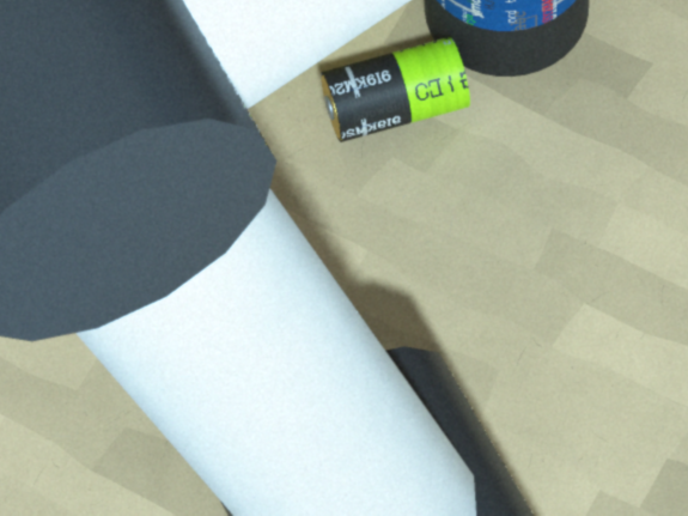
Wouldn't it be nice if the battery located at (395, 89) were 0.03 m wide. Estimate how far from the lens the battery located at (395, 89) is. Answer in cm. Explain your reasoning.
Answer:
Physical span ≈ 3.2 cm
Endpoints: (385, 54), (404, 123)
Apparent span = √((404 - 385)² + (123 - 54)²) = 72 px
Focal length ≈ 4780 px
Depth = focal length · physical span / apparent span = 4780 · 3.2 / 72 = 212.4 cm
